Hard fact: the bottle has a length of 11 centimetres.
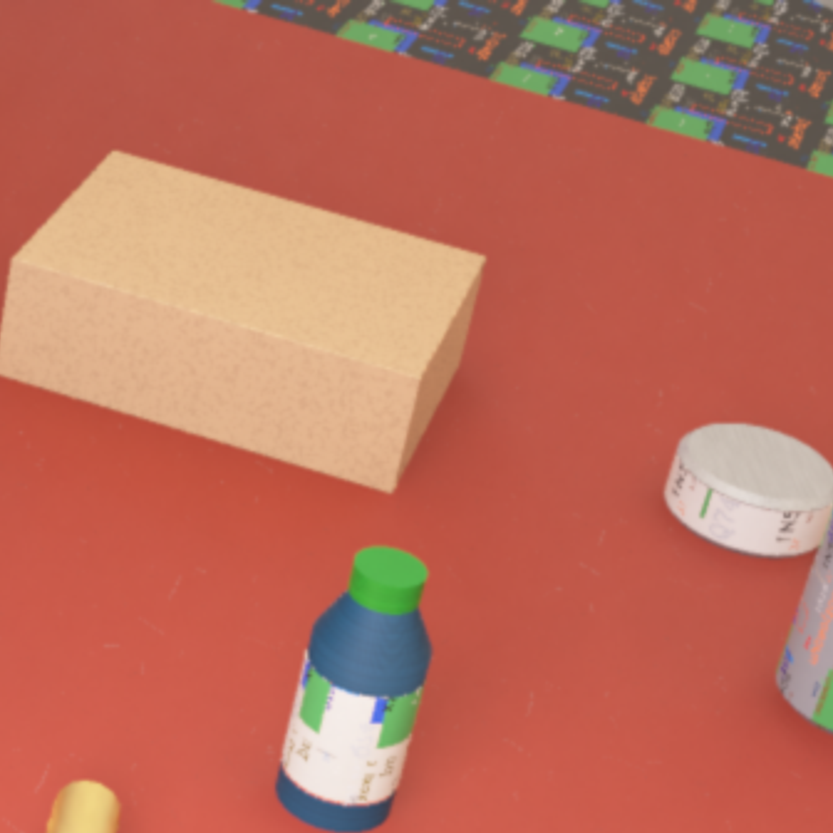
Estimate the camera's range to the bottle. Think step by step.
Actual span ≈ 11.0 cm (your figure)
Endpoints: (324, 829), (395, 548)
Apparent span = √((395 − 324)² + (829 − 548)²) = 290 px
Focal length ≈ 2760 px
Distance from the camera = focal length × actual span / apparent span = 2760 × 11.0 / 290 = 104.7 cm
